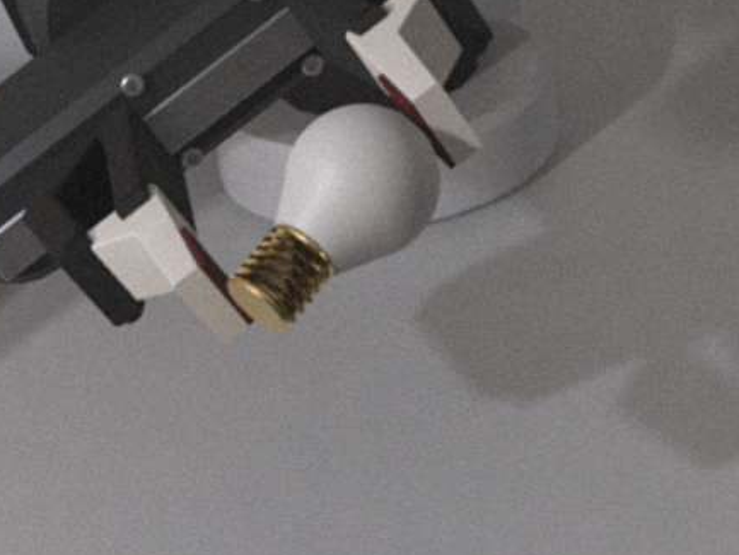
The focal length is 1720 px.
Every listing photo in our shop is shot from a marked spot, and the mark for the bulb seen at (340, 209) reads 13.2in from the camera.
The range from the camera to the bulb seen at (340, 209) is 13.2in.
